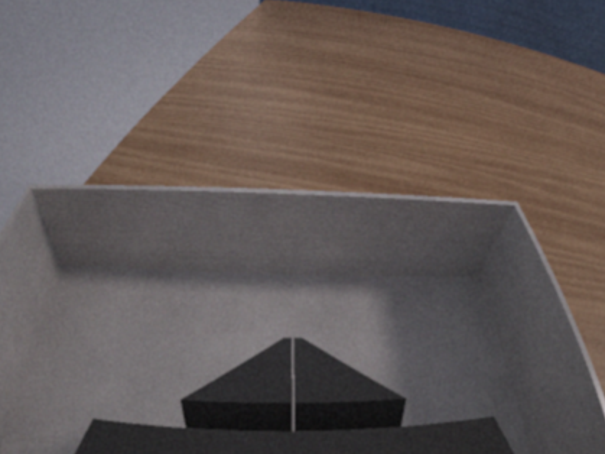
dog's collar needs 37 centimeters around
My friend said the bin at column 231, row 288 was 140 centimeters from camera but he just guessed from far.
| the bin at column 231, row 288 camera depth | 25 centimeters |
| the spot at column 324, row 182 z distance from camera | 33 centimeters |
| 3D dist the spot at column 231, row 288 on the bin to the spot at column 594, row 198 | 34 centimeters |
